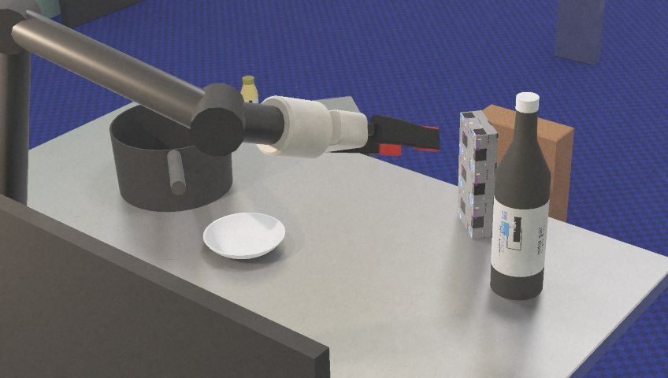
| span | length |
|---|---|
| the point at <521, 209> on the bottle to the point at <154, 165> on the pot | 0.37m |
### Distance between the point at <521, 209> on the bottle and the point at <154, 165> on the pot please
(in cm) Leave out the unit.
37

